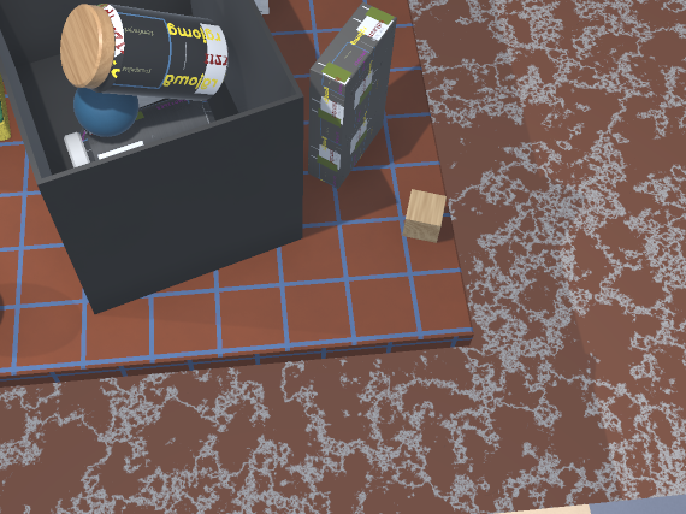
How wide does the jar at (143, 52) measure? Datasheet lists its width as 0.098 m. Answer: The jar at (143, 52) has a width of 0.098 m.
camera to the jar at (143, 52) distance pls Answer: The camera sees the jar at (143, 52) at a depth of 1.071 m.
